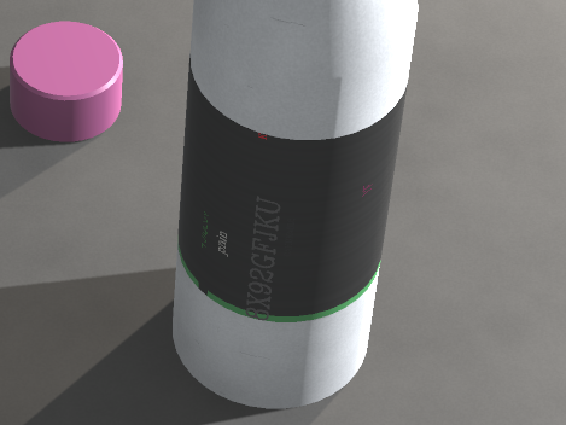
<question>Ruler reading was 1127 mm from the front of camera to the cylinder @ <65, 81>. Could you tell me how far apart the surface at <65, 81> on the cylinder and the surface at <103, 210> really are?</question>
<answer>about 58 mm</answer>
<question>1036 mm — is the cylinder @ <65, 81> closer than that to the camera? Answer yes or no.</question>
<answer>no</answer>
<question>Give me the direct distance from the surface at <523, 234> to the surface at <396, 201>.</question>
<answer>about 56 mm</answer>
